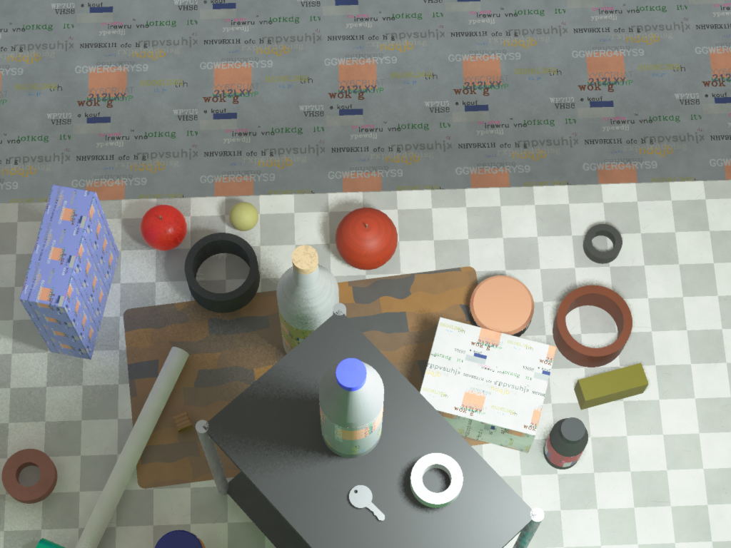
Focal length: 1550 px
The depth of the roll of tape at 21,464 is 1.98m.
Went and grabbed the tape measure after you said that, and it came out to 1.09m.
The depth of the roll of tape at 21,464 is 1.09m.
